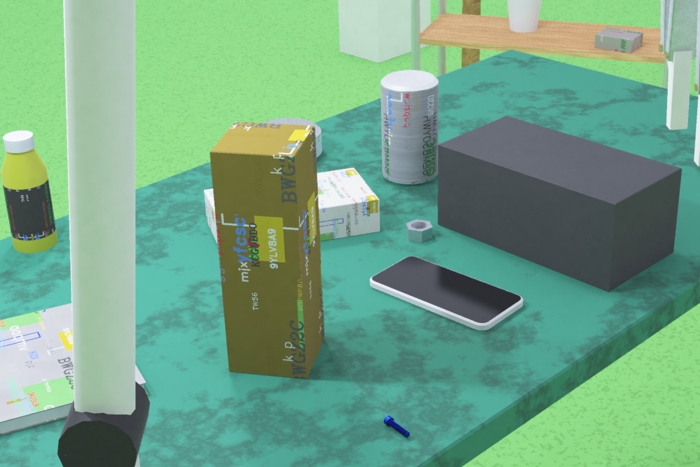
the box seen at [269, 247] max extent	22 cm.
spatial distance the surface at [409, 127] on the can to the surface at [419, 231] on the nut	15.5 cm.
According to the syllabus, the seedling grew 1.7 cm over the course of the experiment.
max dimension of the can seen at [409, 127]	13.3 cm.
